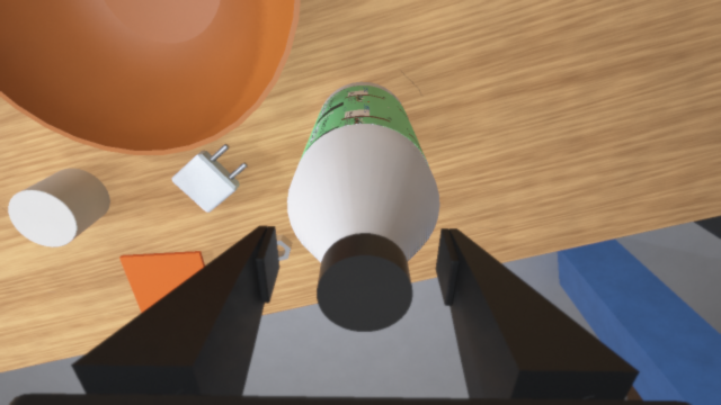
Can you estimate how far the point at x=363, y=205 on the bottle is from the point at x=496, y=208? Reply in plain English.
It's about 21.7 centimeters.
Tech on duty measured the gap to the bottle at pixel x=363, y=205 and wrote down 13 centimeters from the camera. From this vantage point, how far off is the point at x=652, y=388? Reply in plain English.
Depth: 90.1 centimeters.
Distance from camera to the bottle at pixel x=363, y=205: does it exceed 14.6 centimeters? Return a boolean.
false
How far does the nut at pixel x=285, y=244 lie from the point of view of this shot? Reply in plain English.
The depth is 30.6 centimeters.
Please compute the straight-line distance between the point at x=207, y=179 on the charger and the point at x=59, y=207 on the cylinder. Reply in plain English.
I get 9.4 centimeters.
